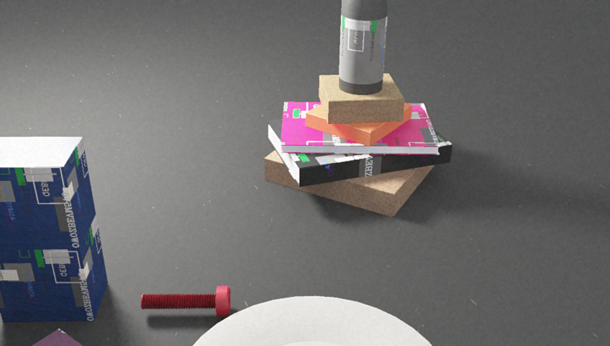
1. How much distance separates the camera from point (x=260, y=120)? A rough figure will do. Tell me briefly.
The camera sees point (x=260, y=120) at a depth of 43 inches.
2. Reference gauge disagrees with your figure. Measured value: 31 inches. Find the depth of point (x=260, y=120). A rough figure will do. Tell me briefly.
The distance between the lens and point (x=260, y=120) is 31 inches.
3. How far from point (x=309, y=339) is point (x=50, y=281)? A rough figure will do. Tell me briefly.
Going straight from point (x=50, y=281) to point (x=309, y=339) covers 7 inches.
